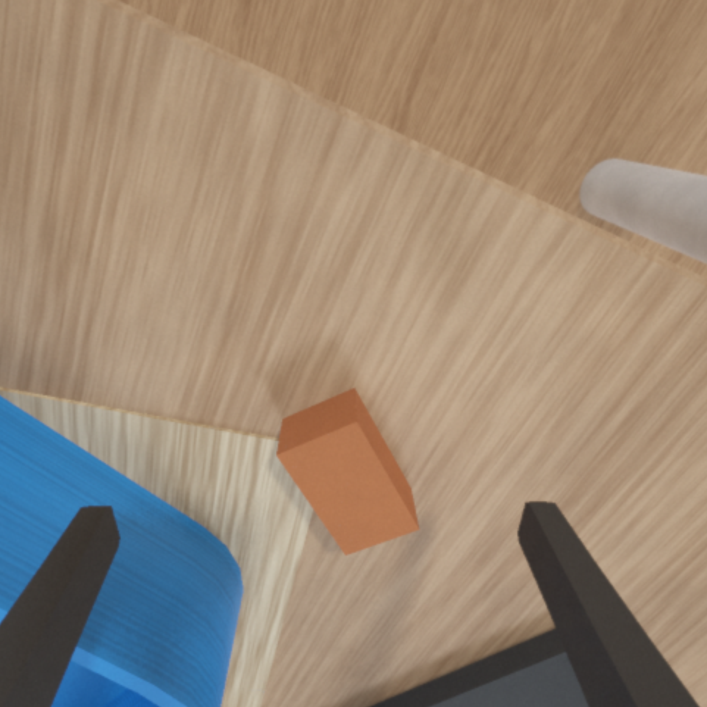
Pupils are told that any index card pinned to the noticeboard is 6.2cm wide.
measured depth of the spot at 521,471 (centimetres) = 18
